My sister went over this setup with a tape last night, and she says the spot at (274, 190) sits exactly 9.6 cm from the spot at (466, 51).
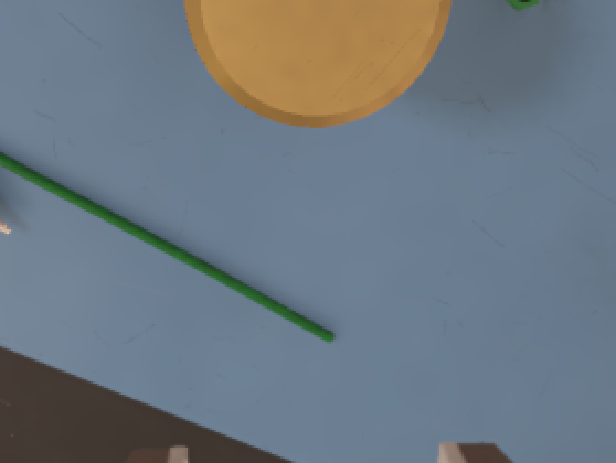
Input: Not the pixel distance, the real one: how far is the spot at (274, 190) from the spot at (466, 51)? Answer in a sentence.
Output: As the crow flies, the spot at (274, 190) to the spot at (466, 51) is 9.6 cm.
